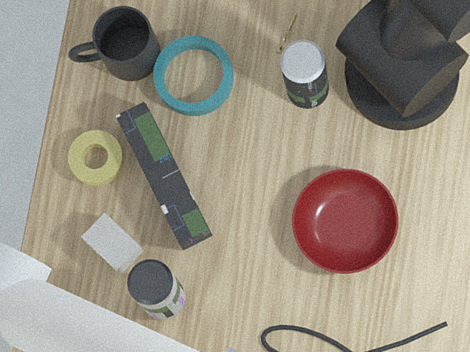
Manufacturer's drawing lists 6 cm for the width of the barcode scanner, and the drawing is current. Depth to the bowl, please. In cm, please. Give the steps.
Actual size ≈ 12.8 cm
Endpoints: (292, 221), (397, 221)
Size in the image = 397 − 292 = 105 px
Focal length ≈ 1860 px
Depth = focal length × actual size ÷ size in the image = 1860 × 12.8 ÷ 105 = 226.7 cm
